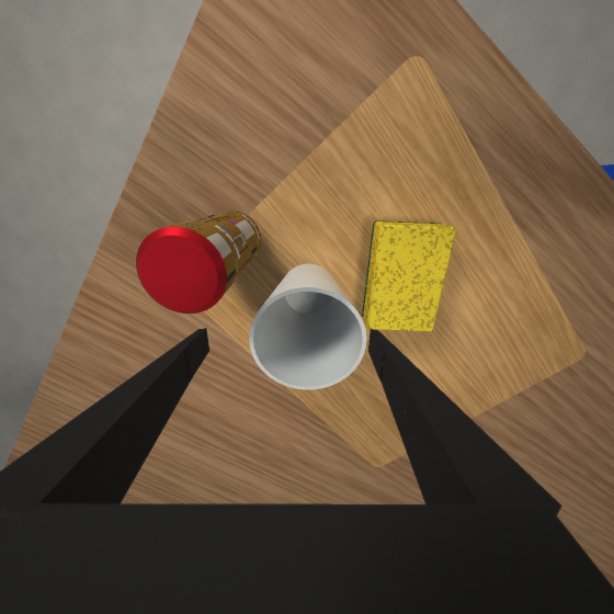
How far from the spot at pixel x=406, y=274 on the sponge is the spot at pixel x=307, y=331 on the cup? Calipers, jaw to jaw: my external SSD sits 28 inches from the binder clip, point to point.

~4 inches

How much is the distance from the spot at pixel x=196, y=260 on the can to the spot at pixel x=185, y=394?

~11 inches

